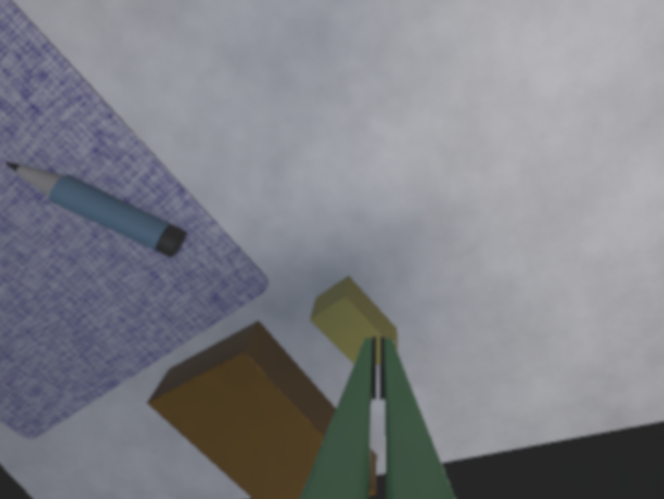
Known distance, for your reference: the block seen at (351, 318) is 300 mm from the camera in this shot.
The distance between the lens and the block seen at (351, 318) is 300 mm.
